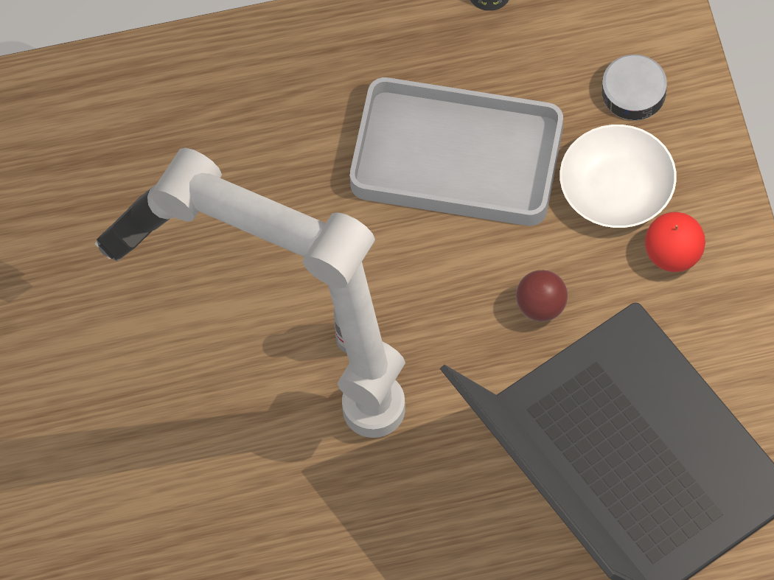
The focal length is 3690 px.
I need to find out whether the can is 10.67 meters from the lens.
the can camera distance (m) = 4.87
